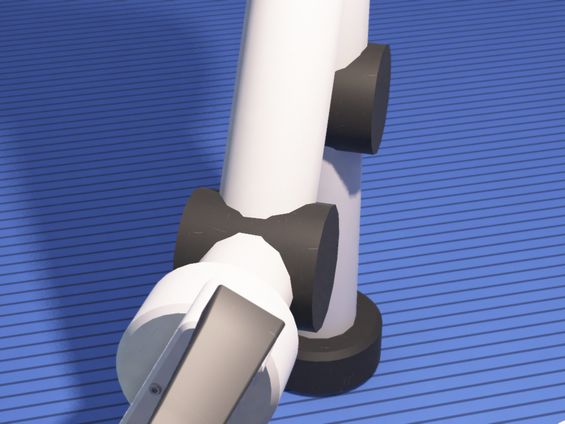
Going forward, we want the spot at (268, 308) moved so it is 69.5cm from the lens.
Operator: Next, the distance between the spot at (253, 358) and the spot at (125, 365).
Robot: About 11.7cm.
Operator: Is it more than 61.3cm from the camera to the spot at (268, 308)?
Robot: Nope.
